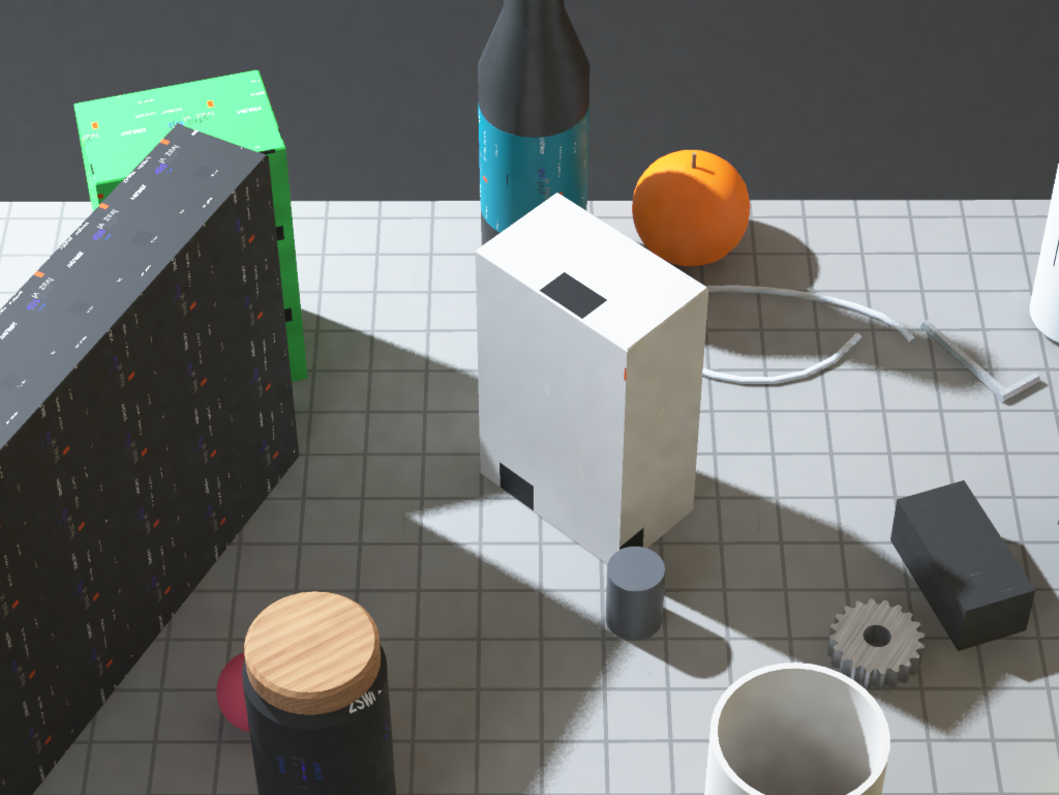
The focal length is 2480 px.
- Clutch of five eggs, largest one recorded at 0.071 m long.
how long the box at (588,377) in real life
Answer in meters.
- 0.178 m end to end.
